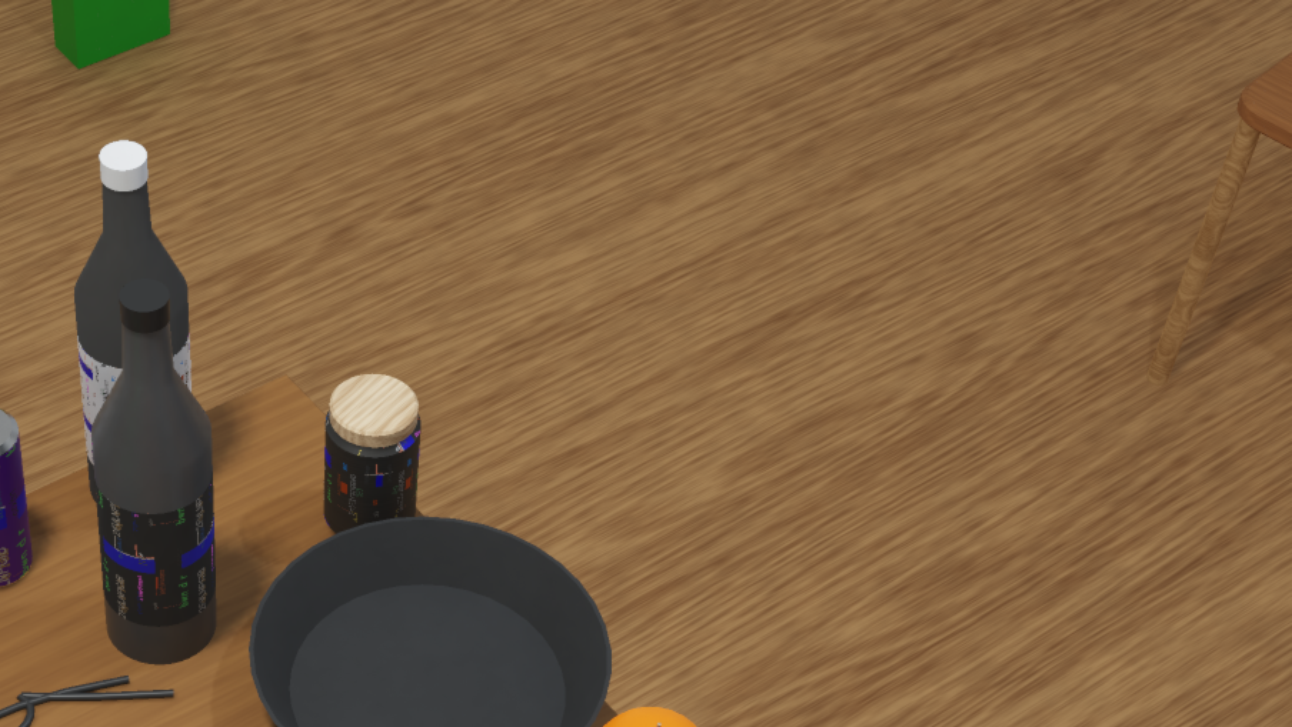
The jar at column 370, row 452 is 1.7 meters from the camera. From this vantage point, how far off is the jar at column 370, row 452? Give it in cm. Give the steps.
Distance: about 170.0 cm (as stated)
Answer: 170.0 cm
